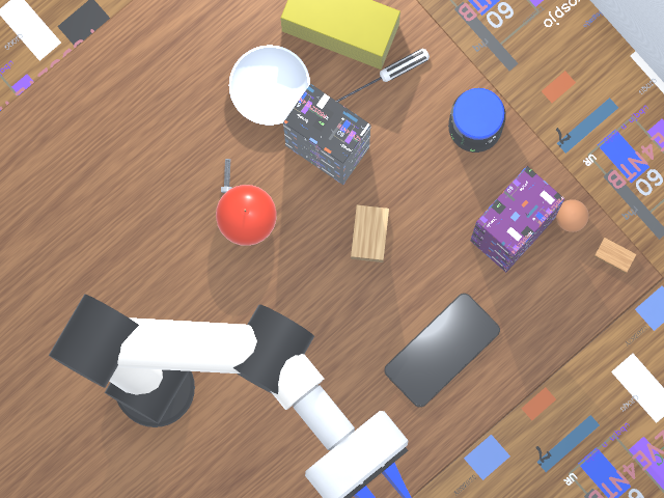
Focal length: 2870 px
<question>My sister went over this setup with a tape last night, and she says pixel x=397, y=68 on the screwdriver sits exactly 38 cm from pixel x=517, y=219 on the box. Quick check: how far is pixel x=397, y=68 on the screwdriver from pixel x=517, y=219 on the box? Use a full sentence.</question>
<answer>Measured in 3D, the distance from pixel x=397, y=68 on the screwdriver to pixel x=517, y=219 on the box is 38 cm.</answer>
